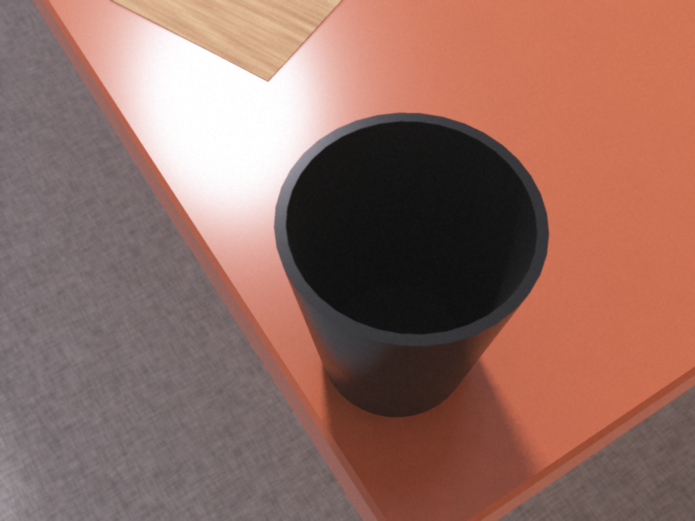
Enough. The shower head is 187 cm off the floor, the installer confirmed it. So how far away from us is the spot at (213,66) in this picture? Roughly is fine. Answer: Approx. 35 cm
